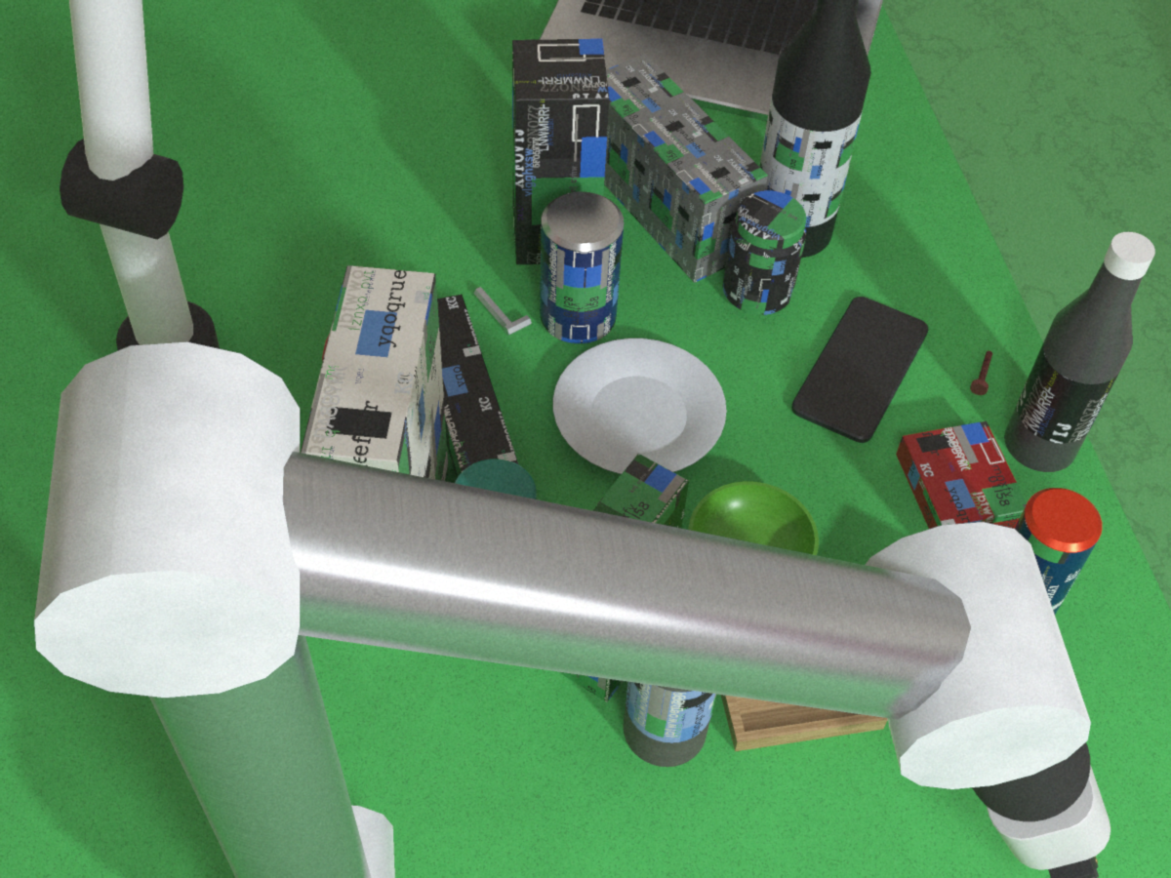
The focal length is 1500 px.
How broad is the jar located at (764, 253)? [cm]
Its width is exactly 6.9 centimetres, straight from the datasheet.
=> 6.9
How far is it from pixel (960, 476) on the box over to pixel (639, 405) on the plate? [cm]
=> 30.3
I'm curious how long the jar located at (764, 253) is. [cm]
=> 12.1
